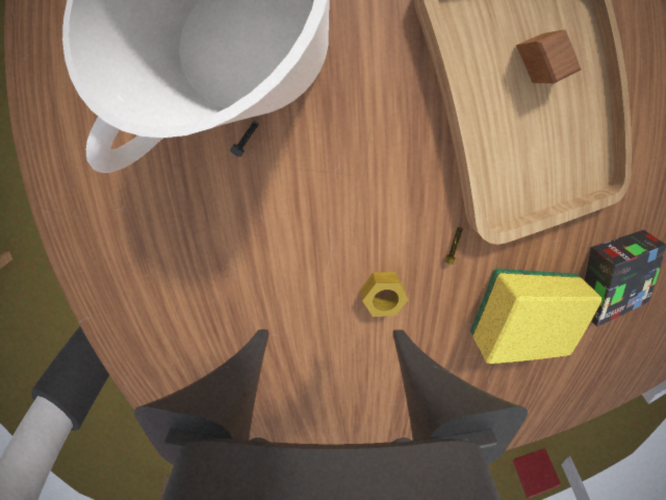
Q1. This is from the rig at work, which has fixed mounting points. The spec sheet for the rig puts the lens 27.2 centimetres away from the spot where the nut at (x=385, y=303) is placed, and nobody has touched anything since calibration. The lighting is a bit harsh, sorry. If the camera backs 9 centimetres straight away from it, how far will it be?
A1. 36.2 centimetres

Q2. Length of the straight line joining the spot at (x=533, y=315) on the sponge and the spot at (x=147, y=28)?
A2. 35.1 centimetres

